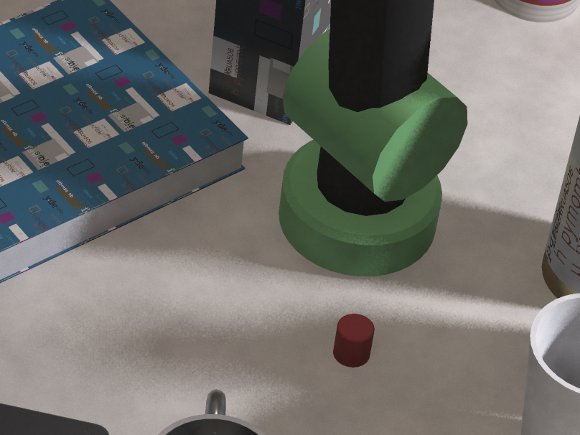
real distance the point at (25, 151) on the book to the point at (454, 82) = 11.5 inches
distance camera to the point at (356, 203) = 47.7 inches
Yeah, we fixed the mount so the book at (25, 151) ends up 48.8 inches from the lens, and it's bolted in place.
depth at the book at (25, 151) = 48.8 inches
